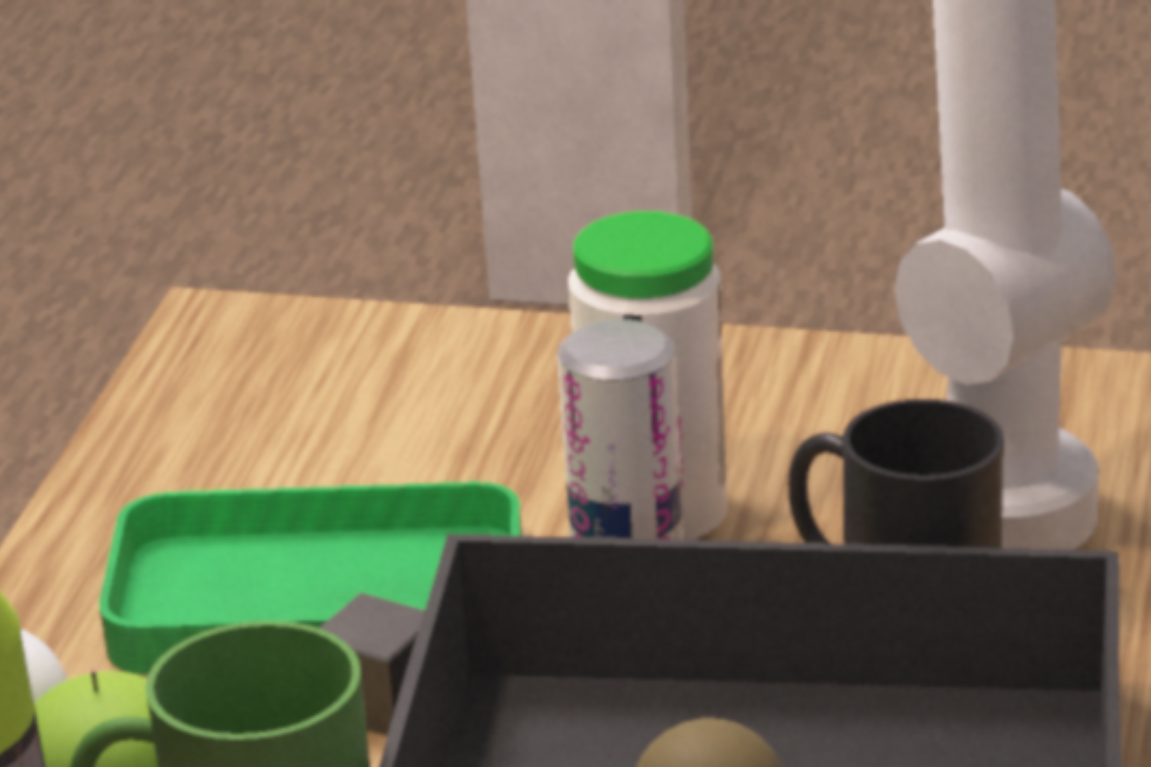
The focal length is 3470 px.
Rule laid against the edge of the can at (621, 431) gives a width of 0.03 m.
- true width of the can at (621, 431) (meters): 0.03
